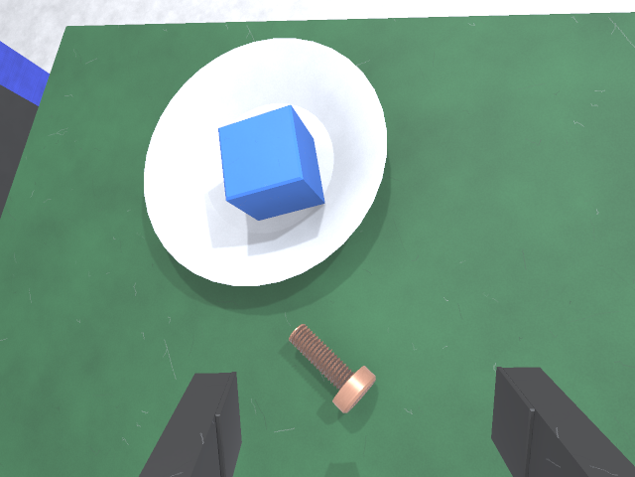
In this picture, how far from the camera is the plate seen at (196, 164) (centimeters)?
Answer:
26.2
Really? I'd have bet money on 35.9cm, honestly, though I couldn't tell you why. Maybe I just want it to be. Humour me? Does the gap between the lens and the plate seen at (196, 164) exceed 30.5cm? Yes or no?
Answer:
No.
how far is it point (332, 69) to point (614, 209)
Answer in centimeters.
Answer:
15.8
